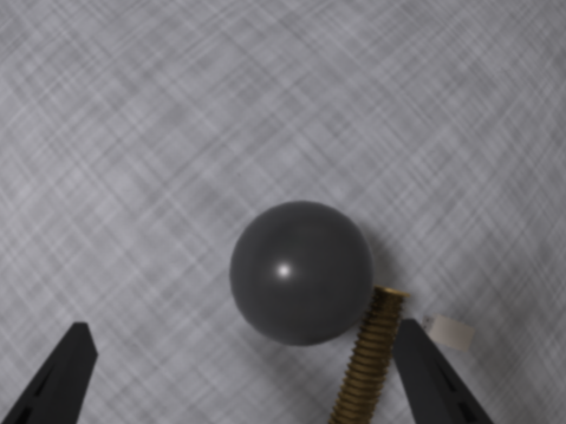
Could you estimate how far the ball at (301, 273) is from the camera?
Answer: 12 cm
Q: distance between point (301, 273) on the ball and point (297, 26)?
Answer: 13.9 cm
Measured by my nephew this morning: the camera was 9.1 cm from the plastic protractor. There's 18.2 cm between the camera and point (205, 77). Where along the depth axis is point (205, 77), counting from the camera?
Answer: 18.2 cm
